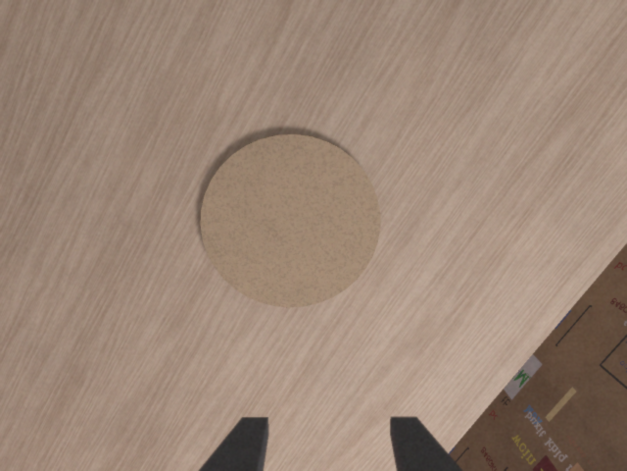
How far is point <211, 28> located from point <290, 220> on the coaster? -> 10.5 cm
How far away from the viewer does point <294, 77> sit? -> 22.2 cm
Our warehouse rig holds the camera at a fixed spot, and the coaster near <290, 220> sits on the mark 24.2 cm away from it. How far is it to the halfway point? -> 12.1 cm
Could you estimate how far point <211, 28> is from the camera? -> 21.4 cm
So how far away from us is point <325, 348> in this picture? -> 27.3 cm
